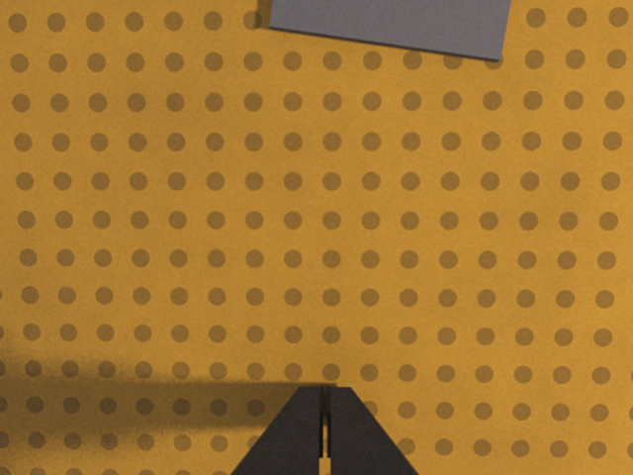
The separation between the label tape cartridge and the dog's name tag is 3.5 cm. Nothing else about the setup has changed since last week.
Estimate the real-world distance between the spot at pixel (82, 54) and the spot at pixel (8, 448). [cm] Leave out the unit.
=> 11.8
